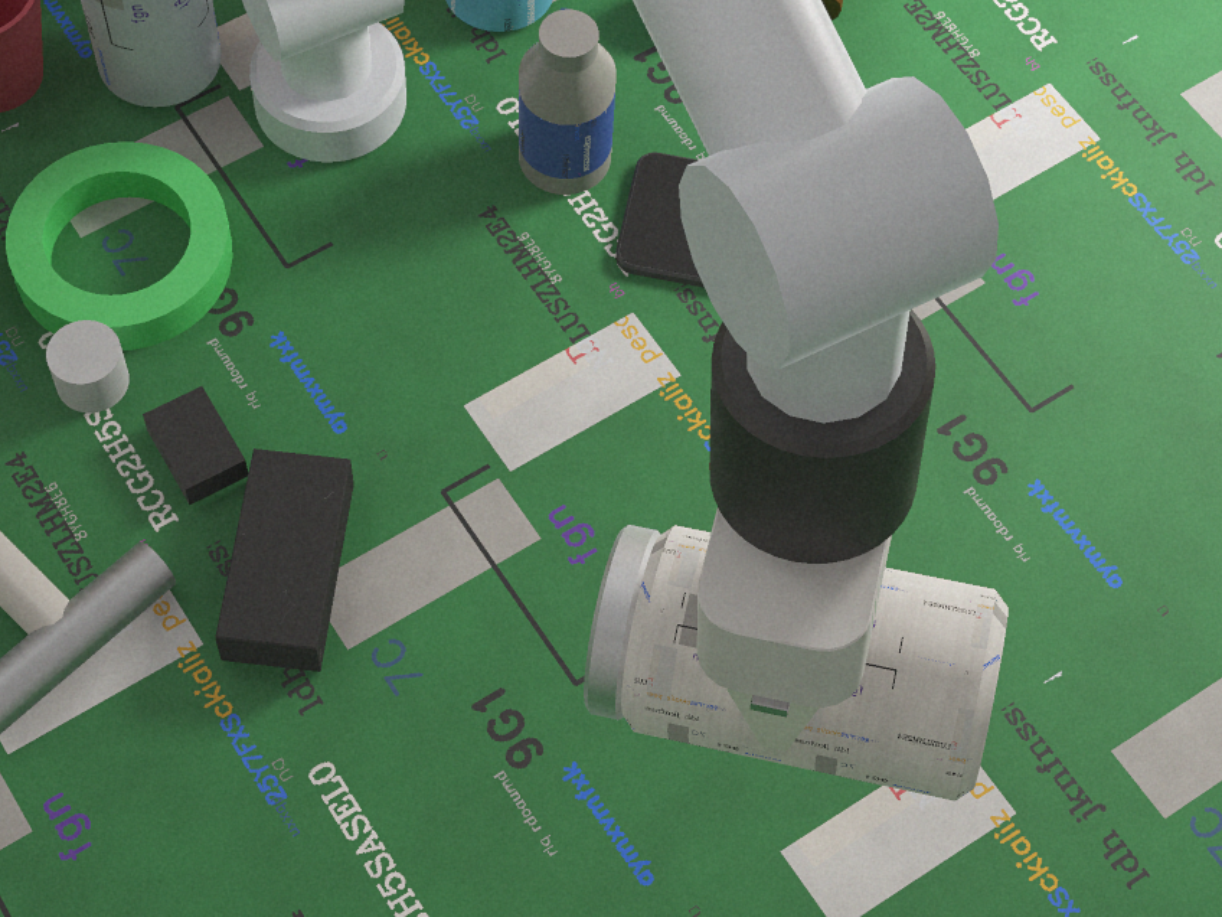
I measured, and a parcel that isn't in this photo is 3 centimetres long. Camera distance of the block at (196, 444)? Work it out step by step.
Physical size ≈ 5.2 cm
Endpoints: (171, 401), (221, 489)
Size in pixels = sqrt((221 - 171)^2 + (489 - 401)^2) = 101 px
Focal length ≈ 2350 px
Depth = focal length * physical size / size in pixels = 2350 * 5.2 / 101 = 121.0 cm
